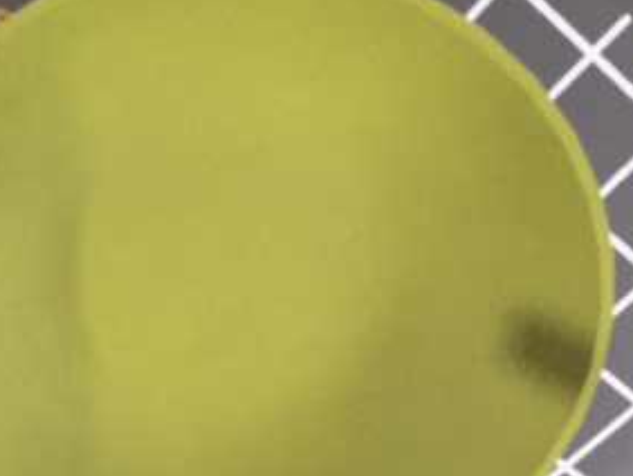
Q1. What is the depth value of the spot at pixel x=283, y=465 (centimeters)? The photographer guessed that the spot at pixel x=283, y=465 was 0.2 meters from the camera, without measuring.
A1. 21.6

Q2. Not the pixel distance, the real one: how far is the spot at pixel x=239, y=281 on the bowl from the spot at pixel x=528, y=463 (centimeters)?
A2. 8.9

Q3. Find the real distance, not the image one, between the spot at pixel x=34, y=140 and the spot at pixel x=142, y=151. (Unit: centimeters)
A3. 2.7

